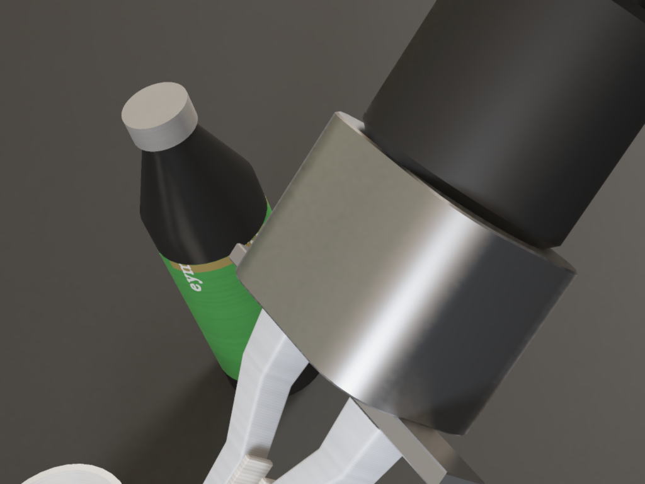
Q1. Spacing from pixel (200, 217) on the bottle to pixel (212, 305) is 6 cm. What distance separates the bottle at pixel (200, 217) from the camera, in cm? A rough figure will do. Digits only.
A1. 58

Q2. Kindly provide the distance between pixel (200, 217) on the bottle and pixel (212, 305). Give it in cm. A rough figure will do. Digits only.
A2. 6

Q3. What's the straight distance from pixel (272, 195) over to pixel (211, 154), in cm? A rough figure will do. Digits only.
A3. 22

